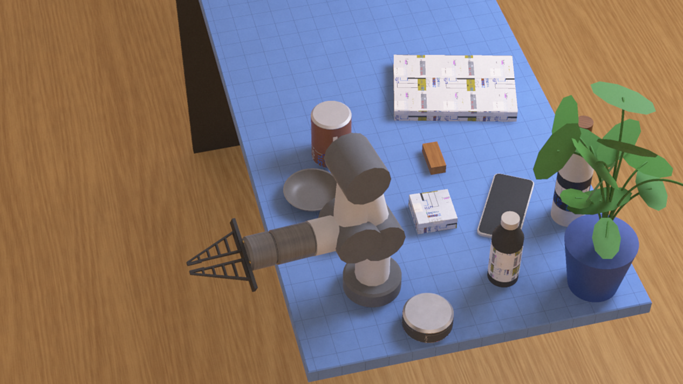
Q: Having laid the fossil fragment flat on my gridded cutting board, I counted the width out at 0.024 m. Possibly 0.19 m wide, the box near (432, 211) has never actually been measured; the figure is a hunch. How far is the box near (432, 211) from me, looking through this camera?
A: 2.44 m
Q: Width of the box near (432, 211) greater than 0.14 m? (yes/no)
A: no
